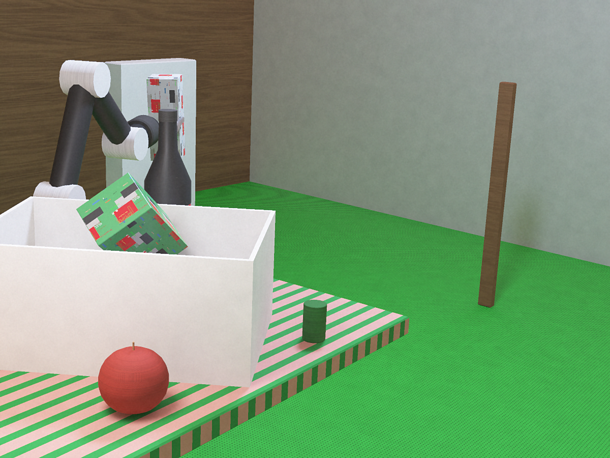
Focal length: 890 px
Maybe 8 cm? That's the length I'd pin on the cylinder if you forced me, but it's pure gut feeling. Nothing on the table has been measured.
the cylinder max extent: 6 cm
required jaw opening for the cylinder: 3 cm
